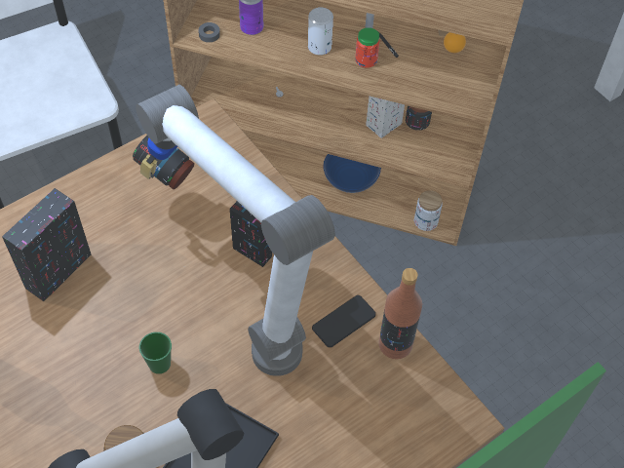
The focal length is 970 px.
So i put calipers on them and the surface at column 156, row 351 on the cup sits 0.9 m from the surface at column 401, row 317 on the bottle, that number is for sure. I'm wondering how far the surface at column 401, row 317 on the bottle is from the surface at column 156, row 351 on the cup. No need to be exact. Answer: 0.9 m.
